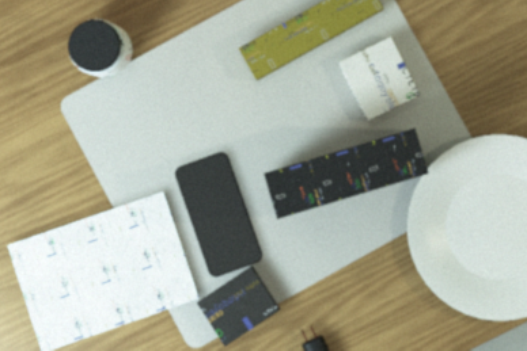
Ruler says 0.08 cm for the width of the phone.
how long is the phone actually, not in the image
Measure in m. 0.15 m
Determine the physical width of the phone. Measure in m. It looks closer to 0.08 m, so I'd double-check that 0.08 cm.
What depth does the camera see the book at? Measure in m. 2.03 m
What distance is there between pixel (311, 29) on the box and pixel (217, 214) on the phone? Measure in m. 0.28 m
